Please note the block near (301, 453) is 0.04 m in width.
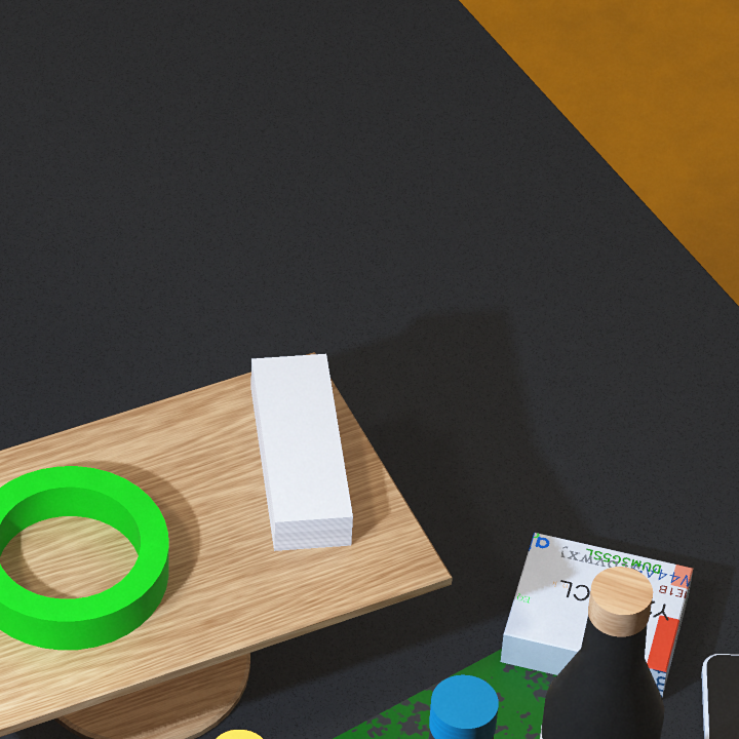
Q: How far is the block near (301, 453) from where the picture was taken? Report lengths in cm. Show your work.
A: Real size: about 4.0 cm (as stated)
Edge pixels: (261, 457), (341, 446)
Size in the image = sqrt((341 - 261)^2 + (457 - 446)^2) = 81 px
Focal length: about 3600 px
Depth = focal length * real size / size in the image = 3600 * 4.0 / 81 = 177.8 cm
